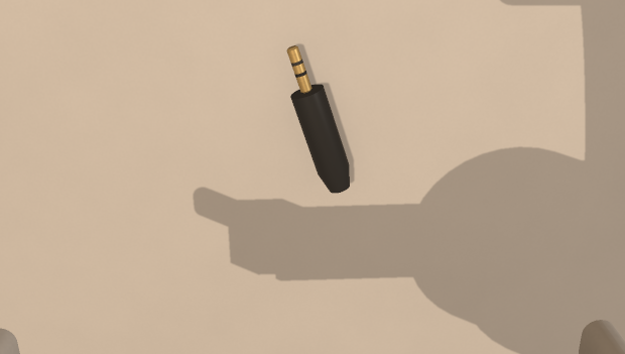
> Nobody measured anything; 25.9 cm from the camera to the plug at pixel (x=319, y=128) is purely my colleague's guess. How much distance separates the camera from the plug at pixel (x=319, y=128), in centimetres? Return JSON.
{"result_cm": 20.1}
